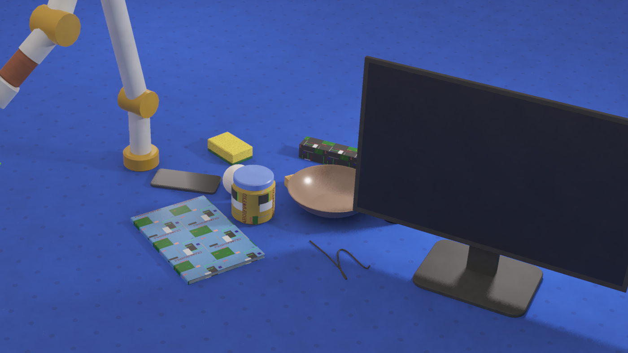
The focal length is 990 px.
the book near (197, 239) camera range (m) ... 1.95
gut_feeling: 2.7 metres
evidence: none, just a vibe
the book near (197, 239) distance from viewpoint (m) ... 1.95
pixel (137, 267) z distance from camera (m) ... 1.87
